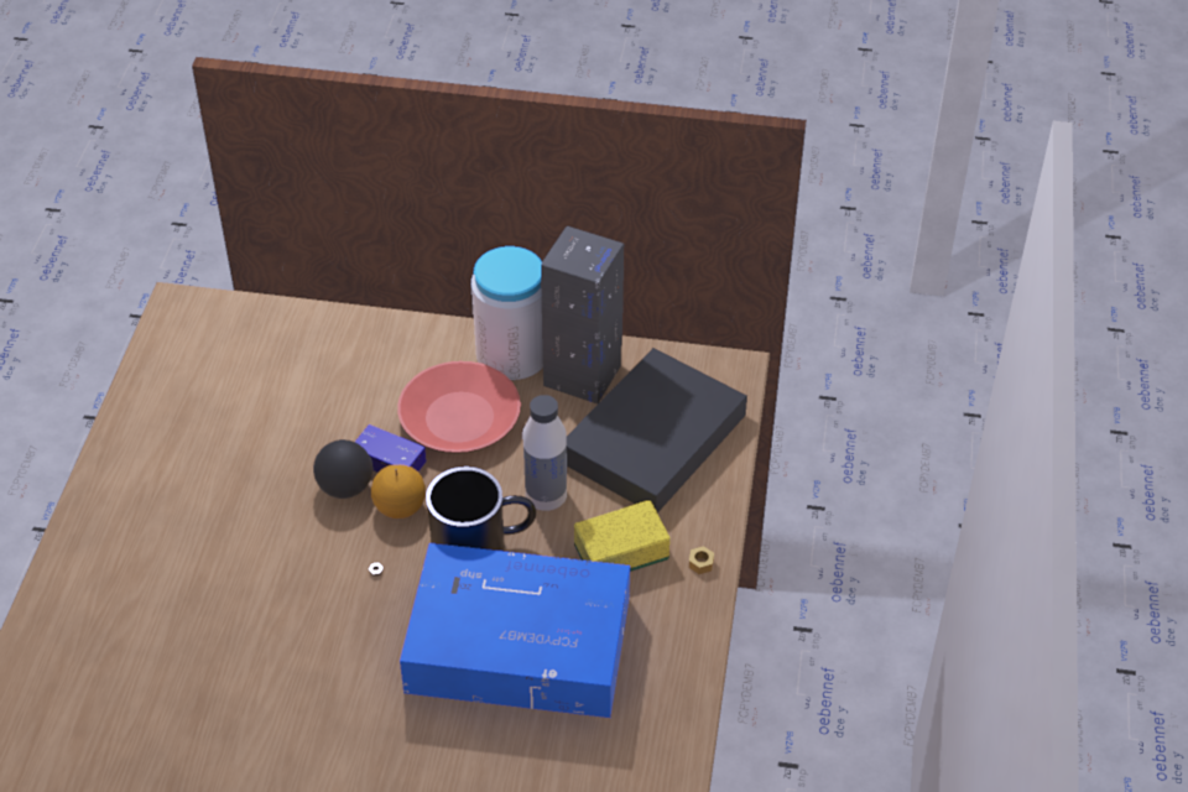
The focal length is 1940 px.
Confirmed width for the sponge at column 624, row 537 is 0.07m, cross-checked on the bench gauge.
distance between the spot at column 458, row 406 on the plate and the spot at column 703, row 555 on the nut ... 0.37m
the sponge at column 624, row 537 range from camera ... 2.17m
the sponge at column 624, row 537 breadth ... 0.07m
